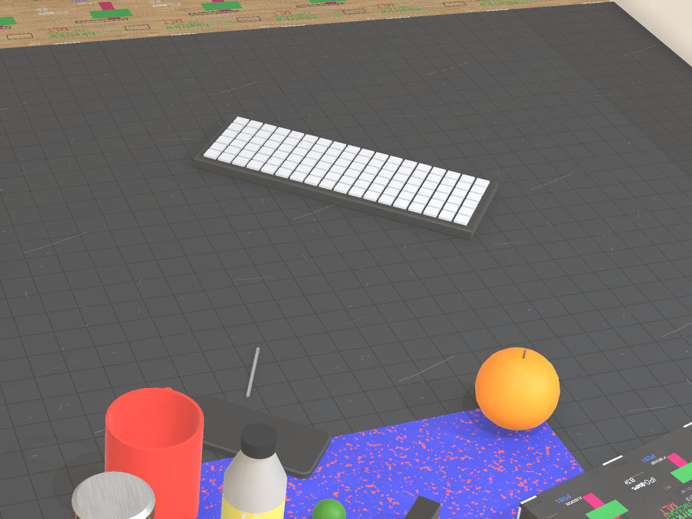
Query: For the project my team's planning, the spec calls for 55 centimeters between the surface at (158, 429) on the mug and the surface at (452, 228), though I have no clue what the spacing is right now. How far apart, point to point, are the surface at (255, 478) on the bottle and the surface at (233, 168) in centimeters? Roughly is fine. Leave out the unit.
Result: 69
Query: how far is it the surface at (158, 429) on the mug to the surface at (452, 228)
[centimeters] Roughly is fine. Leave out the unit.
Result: 56
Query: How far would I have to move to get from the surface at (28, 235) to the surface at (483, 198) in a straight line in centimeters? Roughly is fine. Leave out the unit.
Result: 55
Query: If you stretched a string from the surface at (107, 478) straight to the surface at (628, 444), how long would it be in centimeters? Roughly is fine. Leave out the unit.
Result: 56
